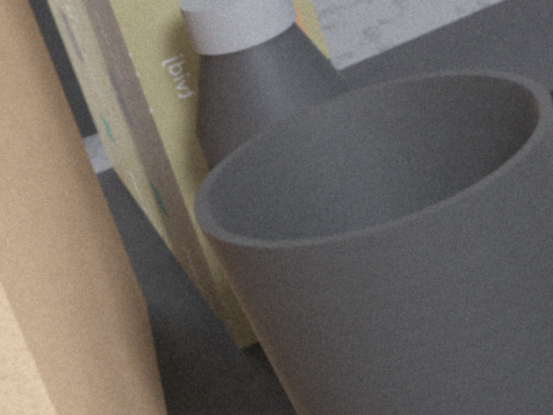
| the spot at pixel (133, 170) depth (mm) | 745 |
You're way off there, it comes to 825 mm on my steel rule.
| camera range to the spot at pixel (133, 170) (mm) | 825 |
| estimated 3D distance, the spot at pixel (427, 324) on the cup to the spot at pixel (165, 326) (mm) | 271 |
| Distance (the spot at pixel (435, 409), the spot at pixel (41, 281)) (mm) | 103 |
